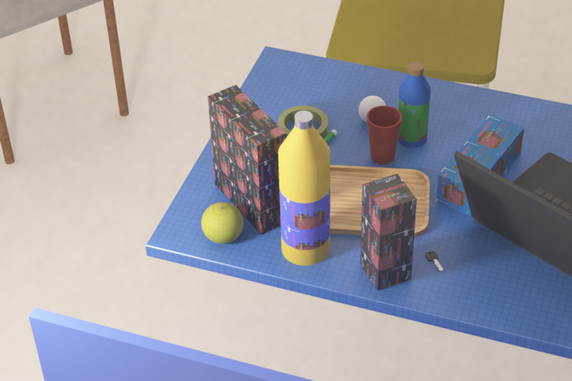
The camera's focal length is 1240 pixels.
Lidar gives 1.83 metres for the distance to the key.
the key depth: 1.83 metres
